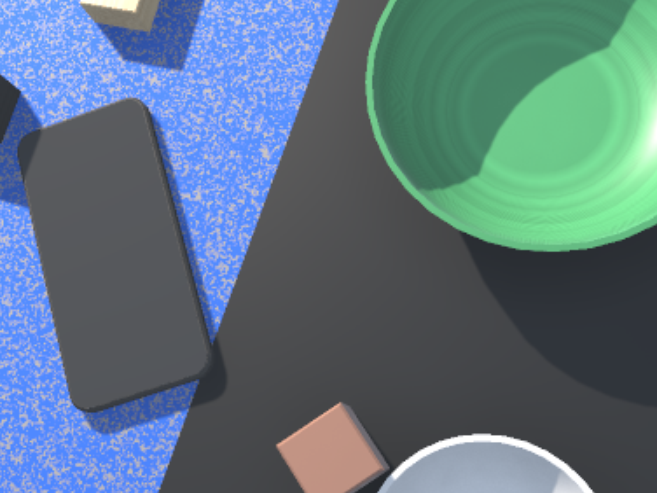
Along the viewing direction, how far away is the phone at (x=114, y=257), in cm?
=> approx. 42.2 centimeters
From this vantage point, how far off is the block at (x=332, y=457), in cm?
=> approx. 35.4 centimeters
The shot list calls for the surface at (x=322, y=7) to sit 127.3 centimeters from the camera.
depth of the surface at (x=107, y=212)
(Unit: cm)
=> approx. 42.8 centimeters
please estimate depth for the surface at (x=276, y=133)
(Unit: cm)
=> approx. 43.4 centimeters
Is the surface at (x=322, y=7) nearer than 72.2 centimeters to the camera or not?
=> yes
